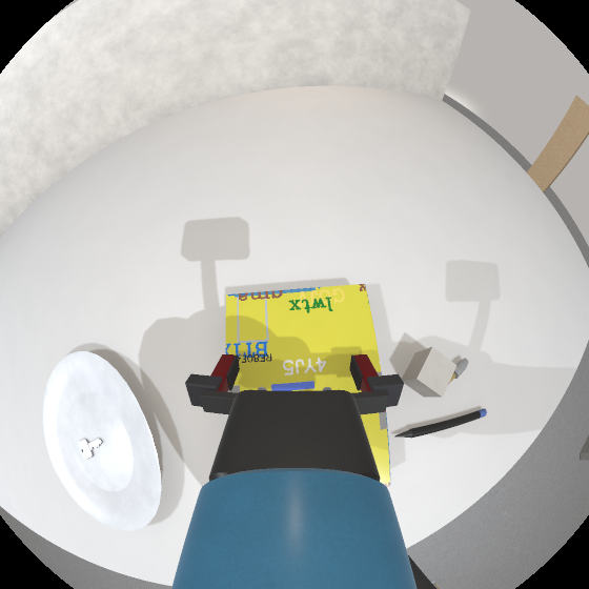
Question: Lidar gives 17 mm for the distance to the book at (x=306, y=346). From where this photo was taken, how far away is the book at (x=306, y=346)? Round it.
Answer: 17 mm can't be right. It looks like about 17 cm.

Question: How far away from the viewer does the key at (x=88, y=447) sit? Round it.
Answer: approximately 14 cm

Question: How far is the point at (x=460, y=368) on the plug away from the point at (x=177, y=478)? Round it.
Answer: approximately 30 cm

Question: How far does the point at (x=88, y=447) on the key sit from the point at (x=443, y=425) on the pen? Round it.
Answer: approximately 38 cm

